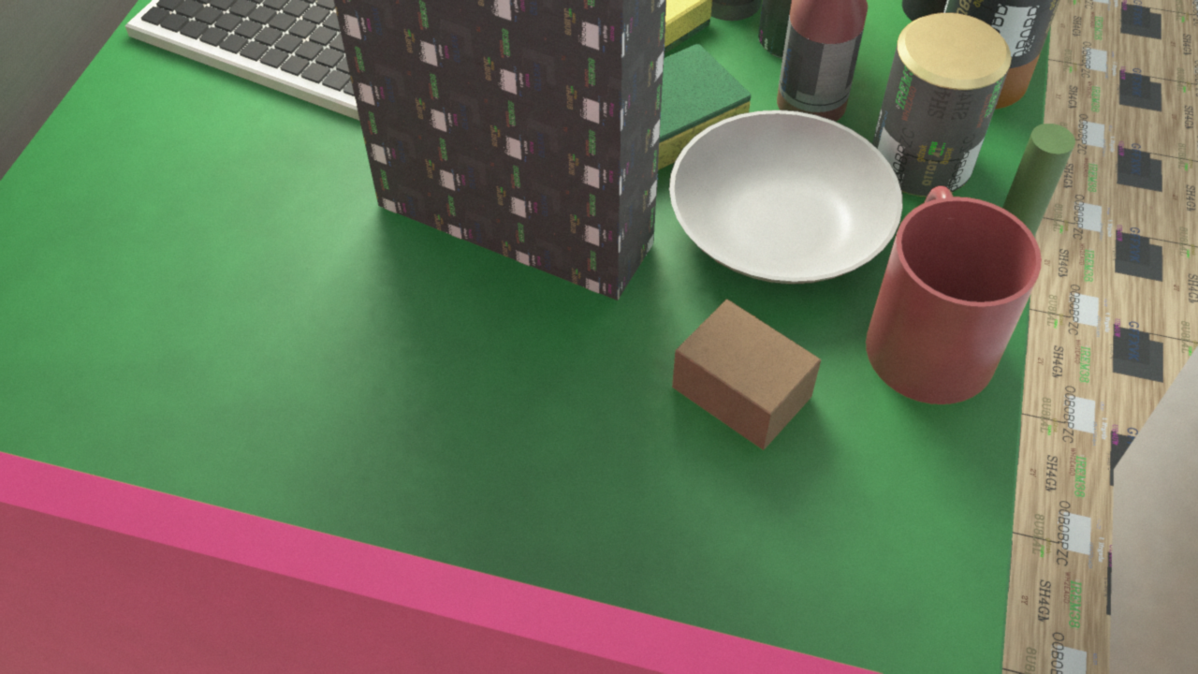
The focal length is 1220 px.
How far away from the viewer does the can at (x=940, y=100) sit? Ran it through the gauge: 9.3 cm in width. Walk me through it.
Real span = 9.3 cm (from the question)
Edge pixels: (886, 87), (989, 121)
Apparent span = √((989 − 886)² + (121 − 87)²) = 108 px
Depth = focal length × real span ÷ apparent span = 1220 × 9.3 ÷ 108 = 105.1 cm
